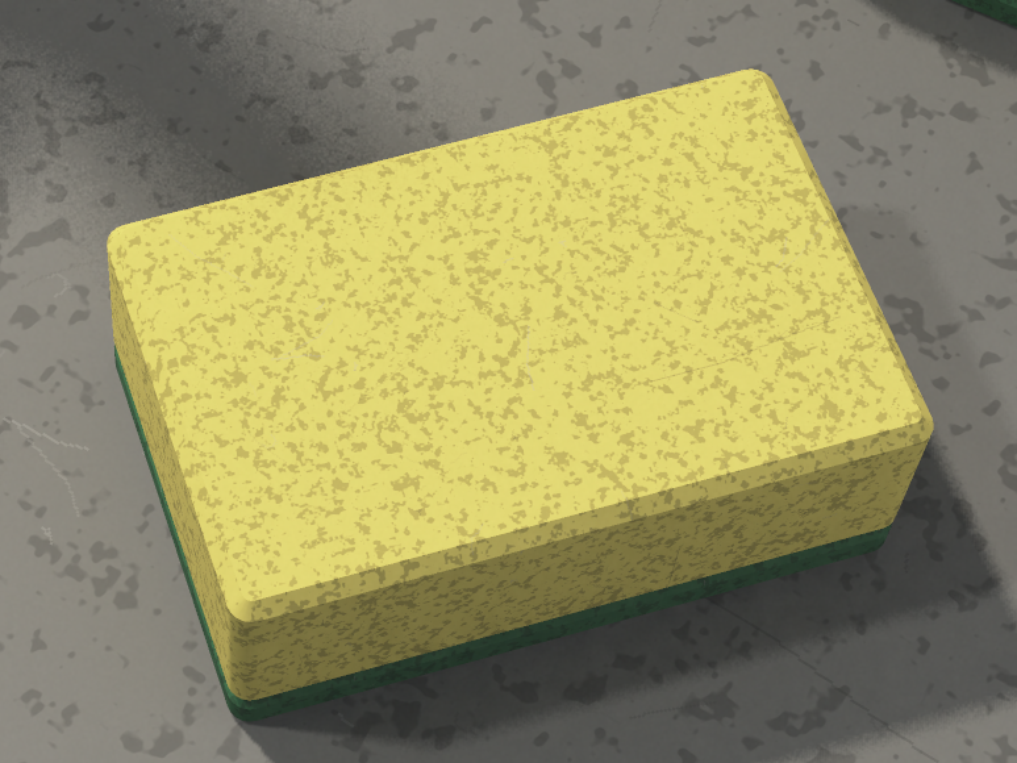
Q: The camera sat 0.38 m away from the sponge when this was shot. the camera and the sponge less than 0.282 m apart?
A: No
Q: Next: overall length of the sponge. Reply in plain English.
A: It's 0.1 m long.
